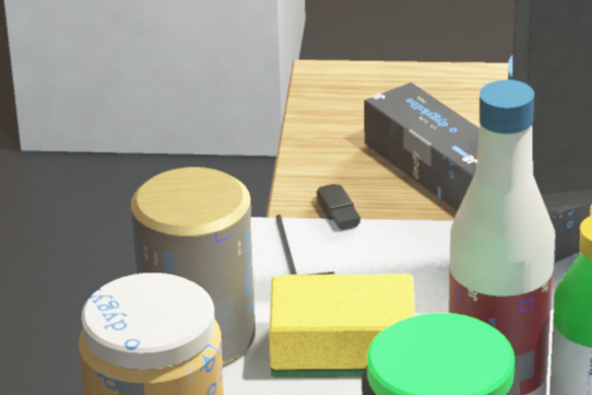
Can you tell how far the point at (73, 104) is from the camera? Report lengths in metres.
2.84 meters.
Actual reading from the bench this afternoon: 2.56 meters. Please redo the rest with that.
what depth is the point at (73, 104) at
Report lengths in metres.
2.56 meters.
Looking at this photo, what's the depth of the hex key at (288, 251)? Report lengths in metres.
1.36 meters.
